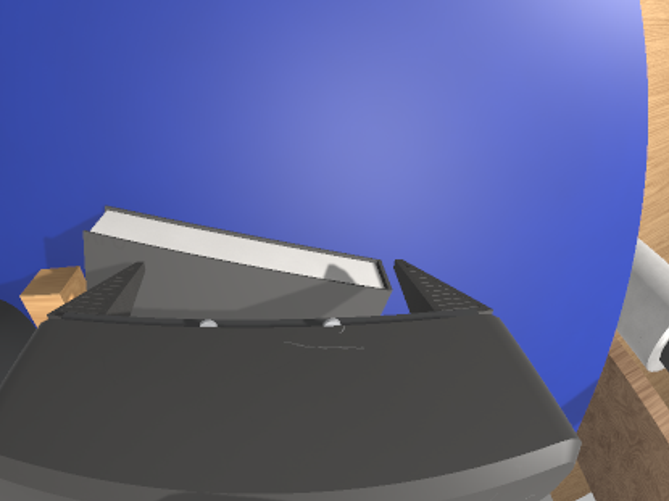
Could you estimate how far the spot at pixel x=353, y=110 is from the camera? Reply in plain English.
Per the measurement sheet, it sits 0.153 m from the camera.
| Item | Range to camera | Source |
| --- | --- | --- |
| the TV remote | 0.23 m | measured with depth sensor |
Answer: I'll go with the given 0.153 m.
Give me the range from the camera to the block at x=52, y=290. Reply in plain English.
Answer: The depth is 0.156 m.
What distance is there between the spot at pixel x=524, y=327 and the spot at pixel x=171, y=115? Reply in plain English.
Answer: I get 0.243 m.
